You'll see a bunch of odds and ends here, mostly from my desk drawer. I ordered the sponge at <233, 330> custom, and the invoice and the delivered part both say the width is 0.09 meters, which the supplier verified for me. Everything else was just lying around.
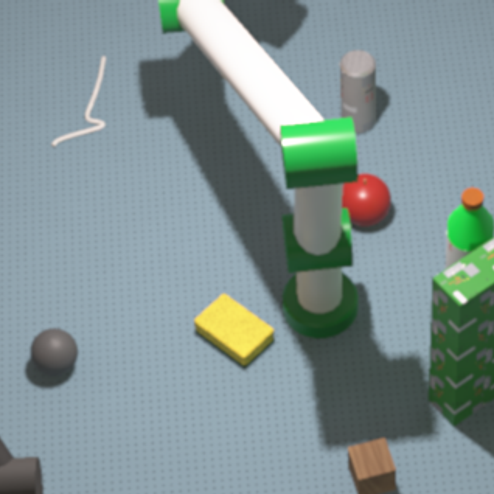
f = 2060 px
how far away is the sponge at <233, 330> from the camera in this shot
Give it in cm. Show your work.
Real size = 9.0 cm (given)
Edges: (220, 348), (248, 311)
Size in pixels = √((248 - 220)² + (348 - 311)²) = 46 px
Depth = focal length · real size / size in pixels = 2060 · 9.0 / 46 = 403.0 cm
